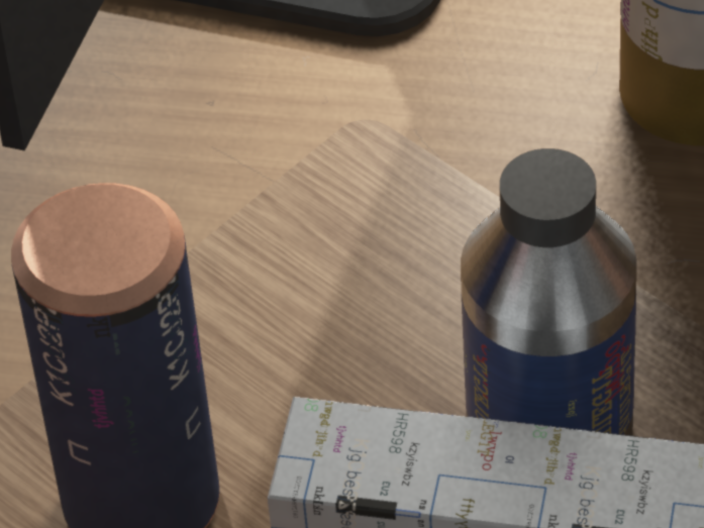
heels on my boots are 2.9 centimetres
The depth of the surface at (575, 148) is 114.8 centimetres.
